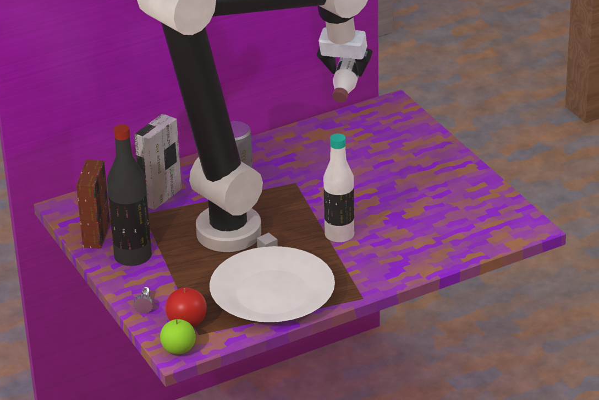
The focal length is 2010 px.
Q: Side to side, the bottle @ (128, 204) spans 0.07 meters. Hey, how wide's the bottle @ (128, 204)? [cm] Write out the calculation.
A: Physical span ≈ 7.0 cm, as given
So the width is 7.0 cm.
